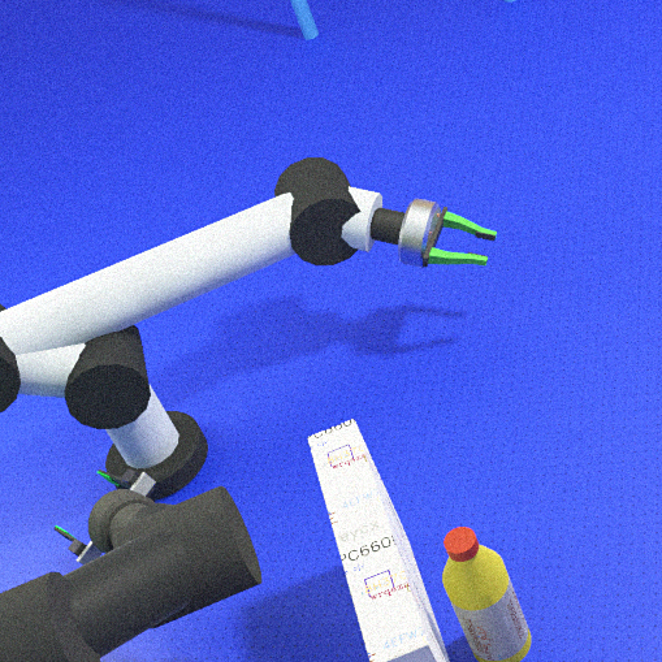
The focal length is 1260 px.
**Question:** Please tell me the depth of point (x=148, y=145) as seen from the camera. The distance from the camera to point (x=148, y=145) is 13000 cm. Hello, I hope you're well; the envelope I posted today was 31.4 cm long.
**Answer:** About 222.5 cm, going by the photo. Is 13000 cm a typo?

